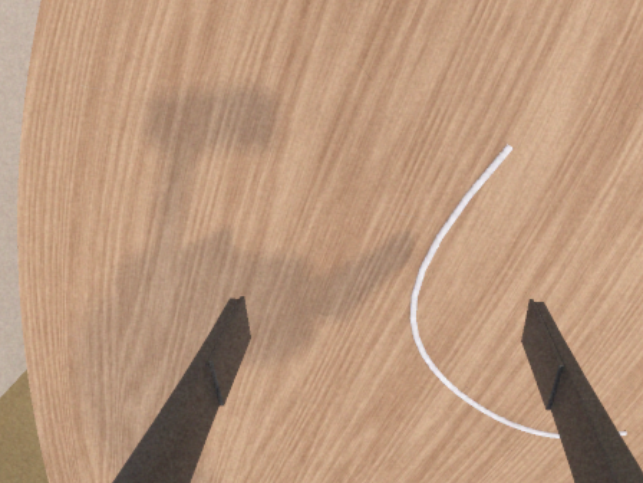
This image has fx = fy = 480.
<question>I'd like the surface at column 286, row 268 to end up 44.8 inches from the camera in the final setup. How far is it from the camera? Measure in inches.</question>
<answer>10.3 inches</answer>
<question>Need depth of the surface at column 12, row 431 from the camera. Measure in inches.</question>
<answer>69 inches</answer>
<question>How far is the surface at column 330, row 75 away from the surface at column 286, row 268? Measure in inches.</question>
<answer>4.2 inches</answer>
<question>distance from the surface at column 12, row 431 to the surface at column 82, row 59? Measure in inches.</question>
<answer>87.4 inches</answer>
